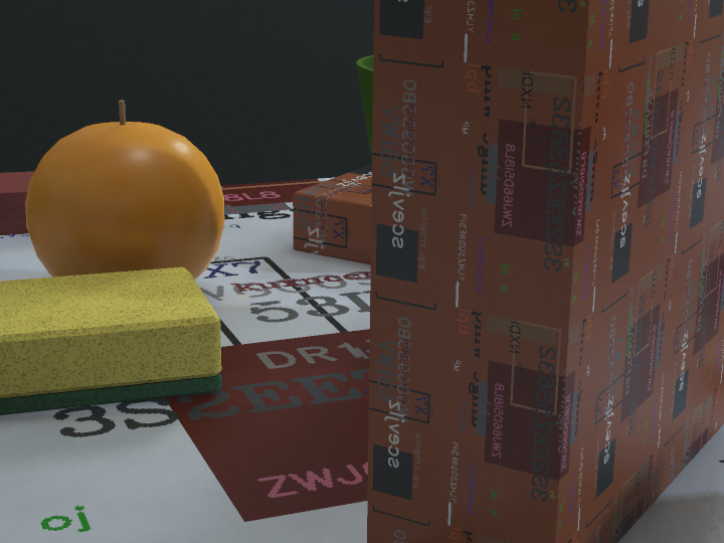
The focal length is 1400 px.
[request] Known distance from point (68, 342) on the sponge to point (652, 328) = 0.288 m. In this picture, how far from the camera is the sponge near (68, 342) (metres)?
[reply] 0.686
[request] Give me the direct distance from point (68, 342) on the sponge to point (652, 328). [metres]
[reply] 0.288
